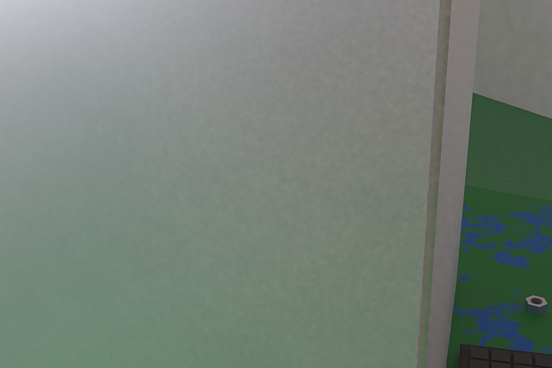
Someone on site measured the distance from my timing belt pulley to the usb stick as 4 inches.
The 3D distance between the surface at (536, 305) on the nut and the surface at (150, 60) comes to 24.7 inches.
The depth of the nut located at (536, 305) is 32 inches.
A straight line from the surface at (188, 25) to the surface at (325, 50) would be 2 inches long.
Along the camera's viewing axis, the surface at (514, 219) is 39.7 inches out.
